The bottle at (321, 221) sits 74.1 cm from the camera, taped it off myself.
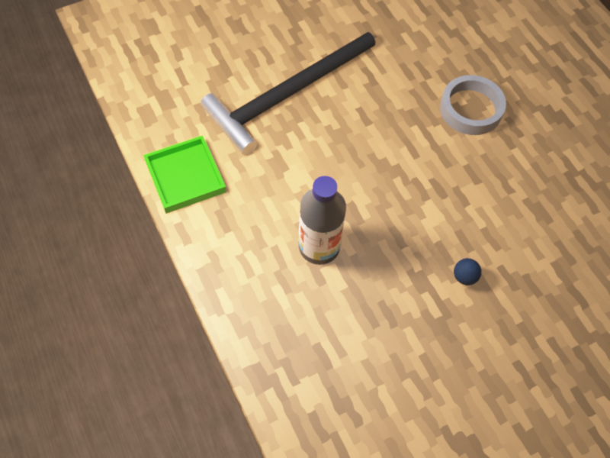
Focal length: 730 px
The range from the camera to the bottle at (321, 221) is 74.1 cm.
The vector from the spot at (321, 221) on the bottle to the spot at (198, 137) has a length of 23 cm.
